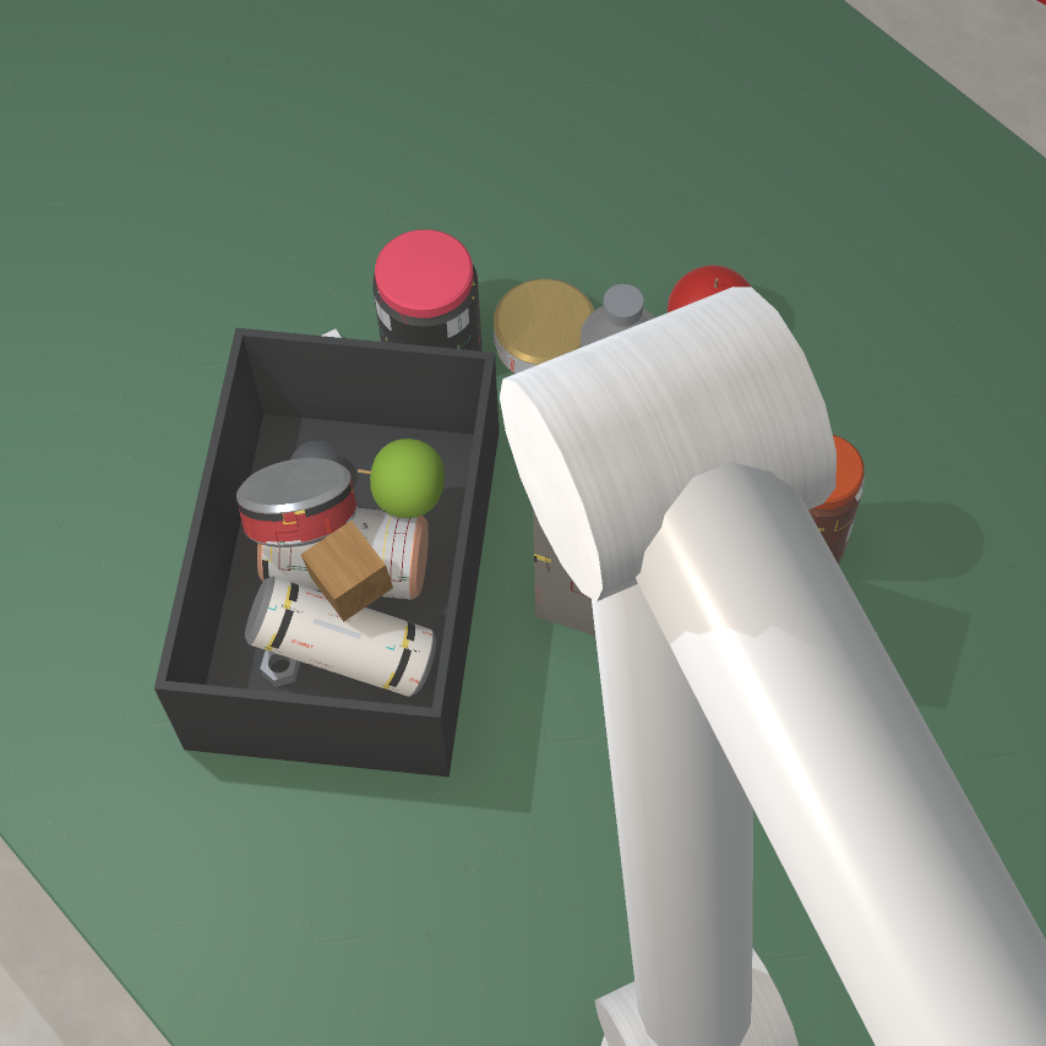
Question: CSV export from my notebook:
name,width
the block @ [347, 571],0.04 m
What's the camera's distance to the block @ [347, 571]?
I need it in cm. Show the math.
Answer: Actual size ≈ 4.0 cm (given)
Edges: (320, 589), (375, 552)
Apparent size = √((375 - 320)² + (589 - 552)²) = 66 px
Focal length ≈ 1900 px
Distance = focal length · actual size / apparent size = 1900 · 4.0 / 66 = 115.2 cm
